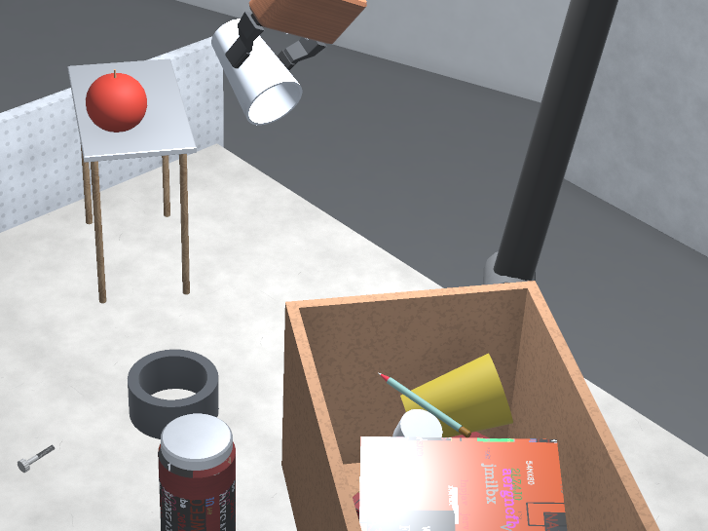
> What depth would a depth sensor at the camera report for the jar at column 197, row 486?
I'd estimate 1.48m.
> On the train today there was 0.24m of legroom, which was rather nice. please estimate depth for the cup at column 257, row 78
Roughly 1.6m from the viewpoint.
